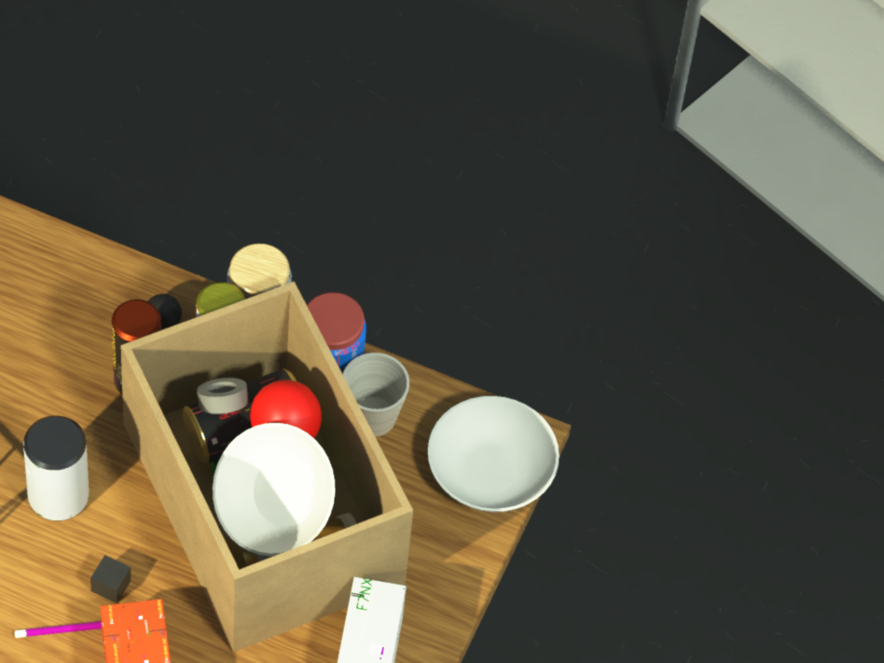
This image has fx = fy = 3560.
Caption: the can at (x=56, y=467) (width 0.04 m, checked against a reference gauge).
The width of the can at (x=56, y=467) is 0.04 m.
